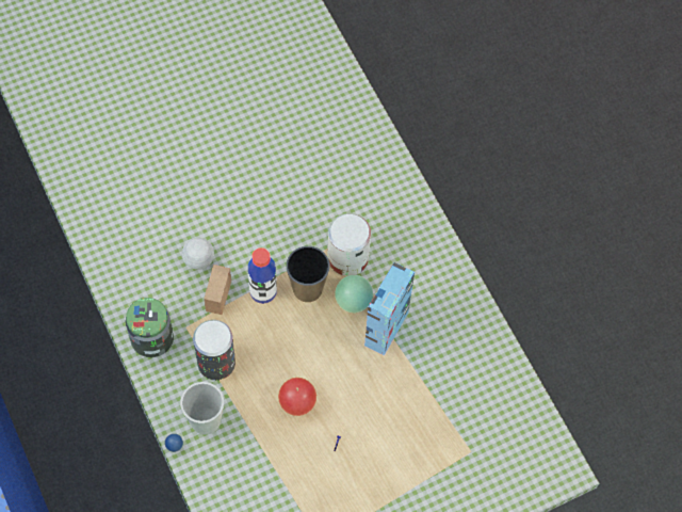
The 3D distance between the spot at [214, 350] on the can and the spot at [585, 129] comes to 1.59 meters.
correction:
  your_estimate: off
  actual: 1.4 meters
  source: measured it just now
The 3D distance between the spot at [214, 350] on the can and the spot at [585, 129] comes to 1.4 meters.
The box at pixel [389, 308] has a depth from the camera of 2.14 meters.
